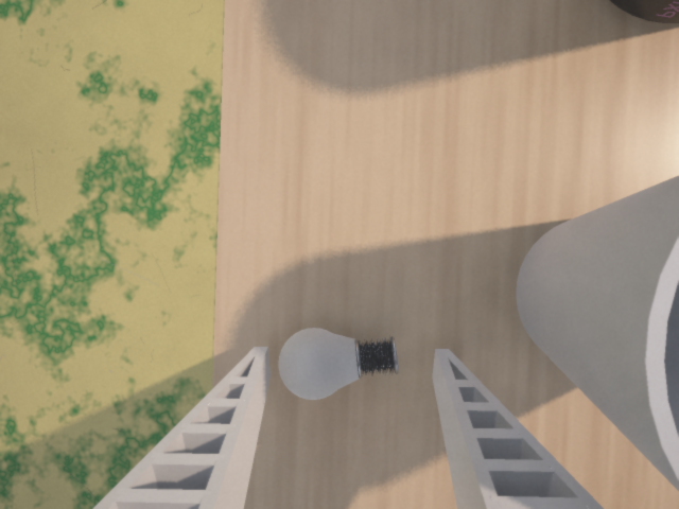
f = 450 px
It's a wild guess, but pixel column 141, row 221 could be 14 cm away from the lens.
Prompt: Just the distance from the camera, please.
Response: About 17.8 cm.

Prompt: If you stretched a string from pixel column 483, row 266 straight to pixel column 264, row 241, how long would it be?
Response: About 8.4 cm.

